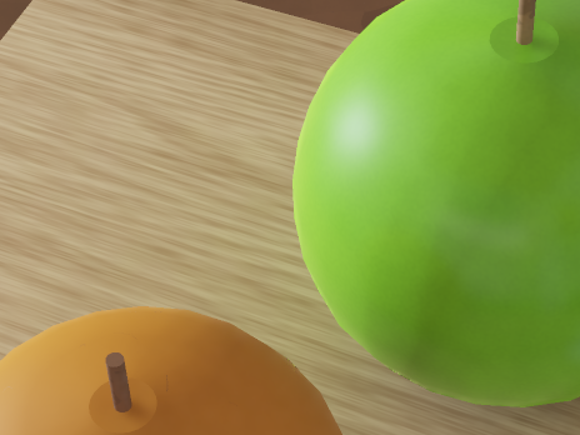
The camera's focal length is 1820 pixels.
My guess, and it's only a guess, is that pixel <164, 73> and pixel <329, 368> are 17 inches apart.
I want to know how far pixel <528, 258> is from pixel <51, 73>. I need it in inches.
Around 5.5 inches.
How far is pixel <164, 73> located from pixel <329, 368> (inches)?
Around 3.3 inches.
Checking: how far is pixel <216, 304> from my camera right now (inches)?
Around 13.2 inches.
